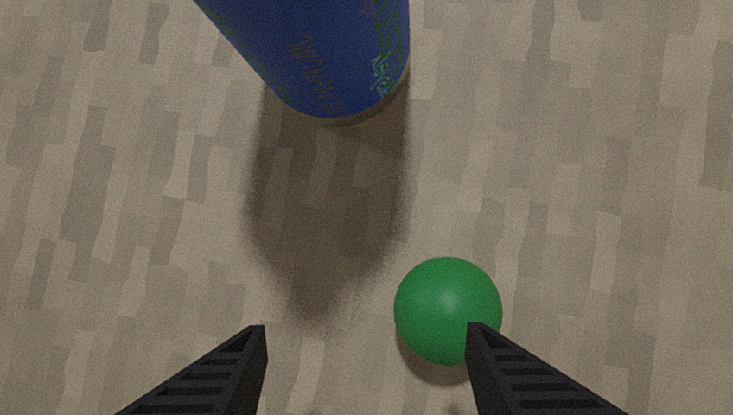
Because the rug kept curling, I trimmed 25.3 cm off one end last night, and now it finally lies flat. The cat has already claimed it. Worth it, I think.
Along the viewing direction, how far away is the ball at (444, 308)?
16.4 cm
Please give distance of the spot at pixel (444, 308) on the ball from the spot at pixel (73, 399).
18.5 cm
